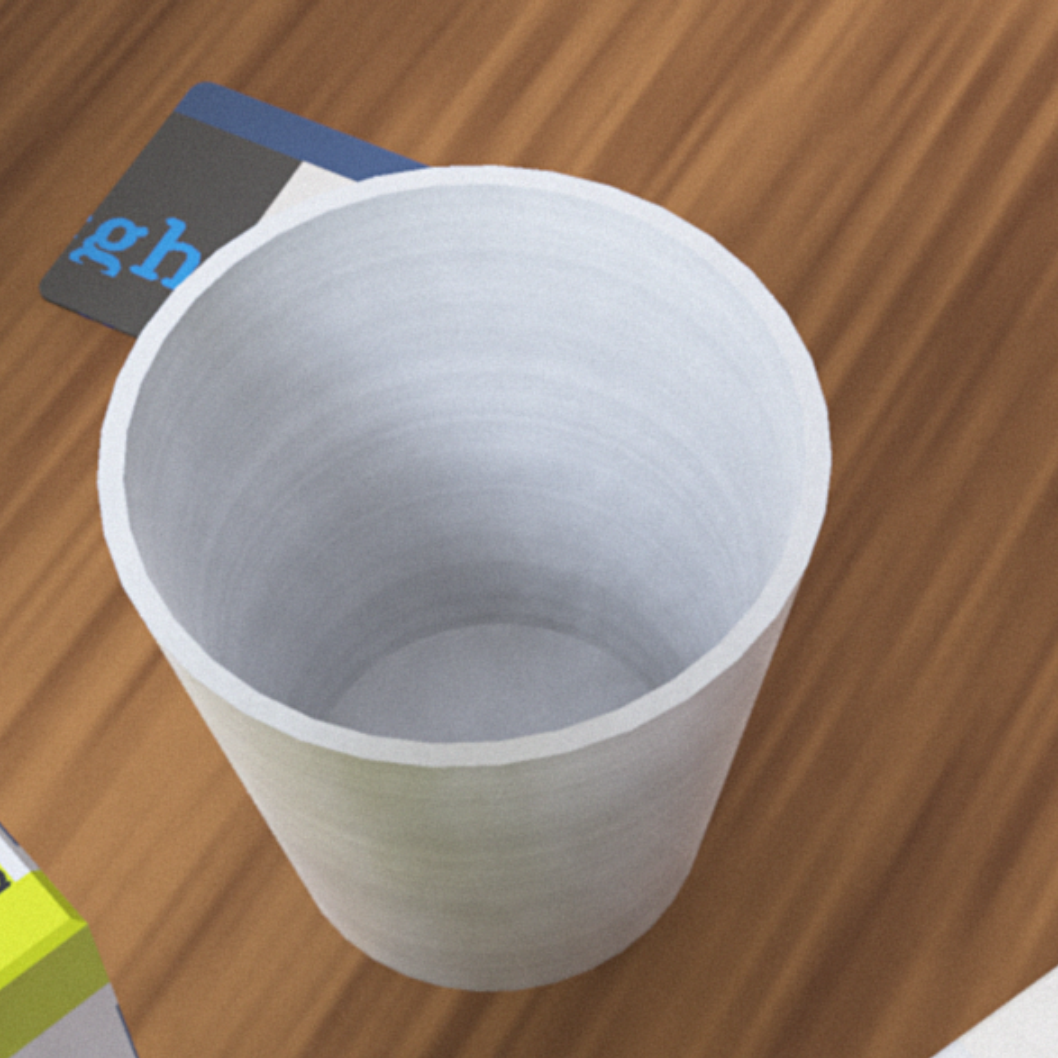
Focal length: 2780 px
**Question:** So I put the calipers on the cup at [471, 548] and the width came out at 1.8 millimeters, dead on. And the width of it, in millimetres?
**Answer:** Roughly 86 millimeters. The 1.8 millimeters figure must have the wrong number or unit.

